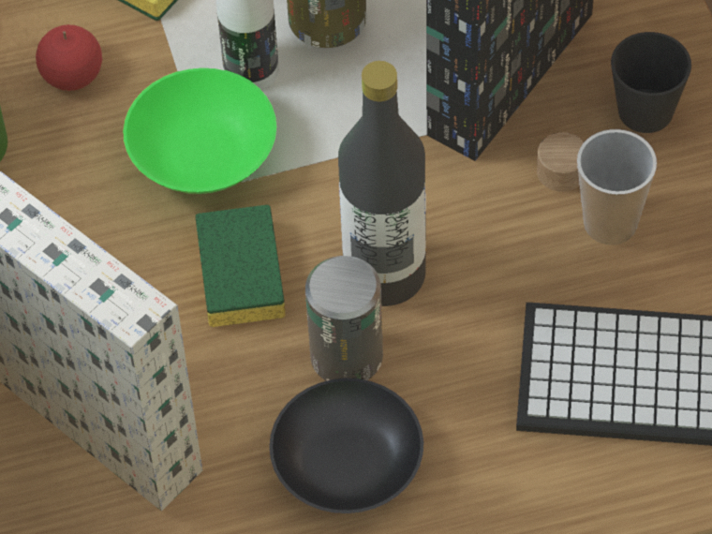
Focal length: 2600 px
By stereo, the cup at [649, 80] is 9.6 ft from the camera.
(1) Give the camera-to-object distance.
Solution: 9.6 ft
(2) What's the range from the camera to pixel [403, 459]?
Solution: 8.8 ft
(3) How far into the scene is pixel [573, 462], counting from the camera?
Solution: 8.8 ft
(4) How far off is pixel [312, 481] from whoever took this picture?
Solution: 8.8 ft
